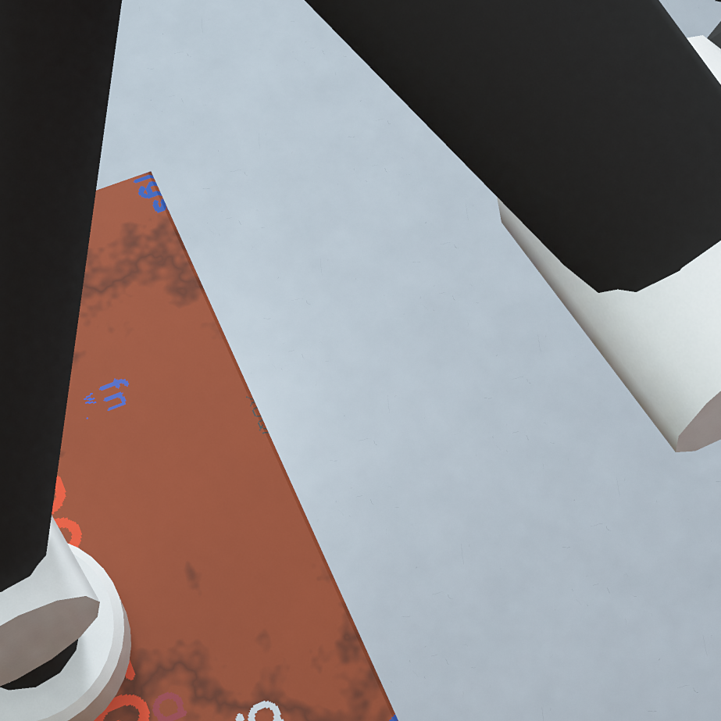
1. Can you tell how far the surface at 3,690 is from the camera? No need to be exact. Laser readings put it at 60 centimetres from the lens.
60 centimetres.
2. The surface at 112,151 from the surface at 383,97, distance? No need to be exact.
About 35 centimetres.
